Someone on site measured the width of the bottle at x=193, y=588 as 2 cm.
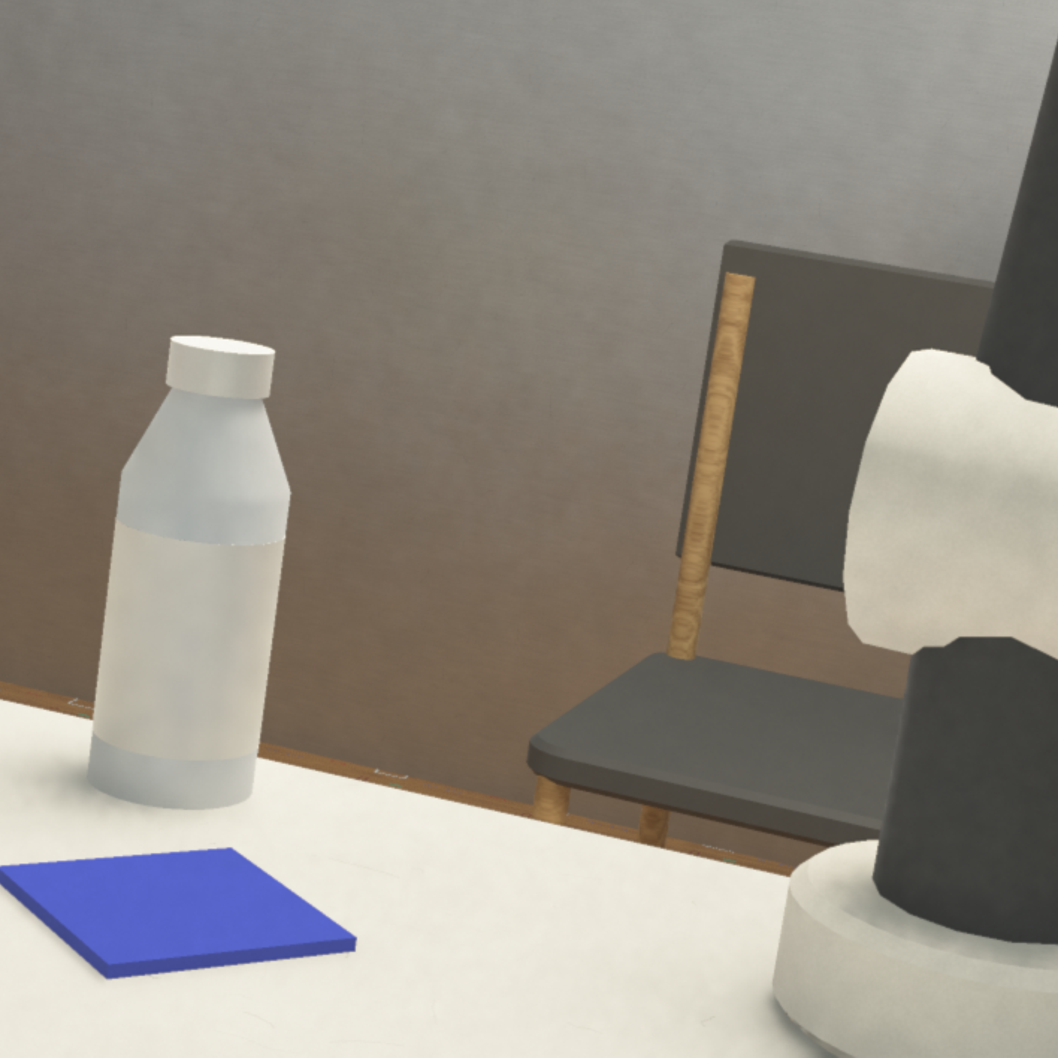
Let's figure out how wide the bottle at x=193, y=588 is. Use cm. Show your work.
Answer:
Physical size ≈ 2.0 cm (your figure)
So the width is 2.0 cm.
